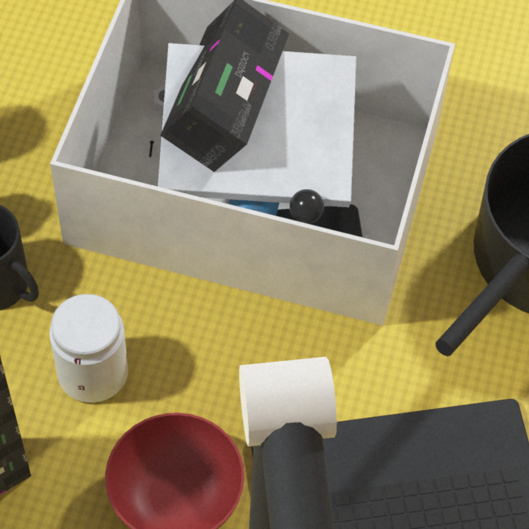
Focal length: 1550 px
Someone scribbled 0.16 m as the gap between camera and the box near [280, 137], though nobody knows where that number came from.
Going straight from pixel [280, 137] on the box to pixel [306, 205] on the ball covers 0.1 m.
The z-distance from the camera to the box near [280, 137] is 1.81 m.
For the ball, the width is 0.04 m.
